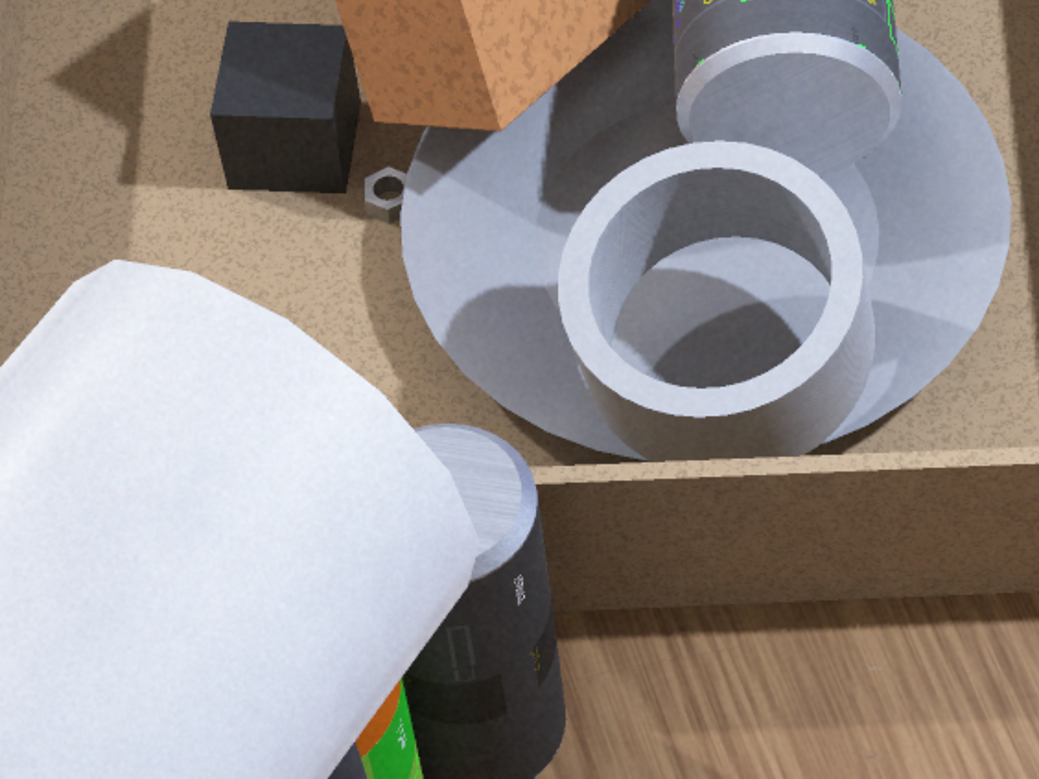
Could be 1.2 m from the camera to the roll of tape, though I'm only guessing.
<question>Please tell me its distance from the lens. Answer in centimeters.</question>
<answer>The distance between the lens and the roll of tape is 106.4 cm.</answer>
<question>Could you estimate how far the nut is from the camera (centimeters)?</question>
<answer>Seen from the camera, the nut lies at a depth of 113.3 cm.</answer>
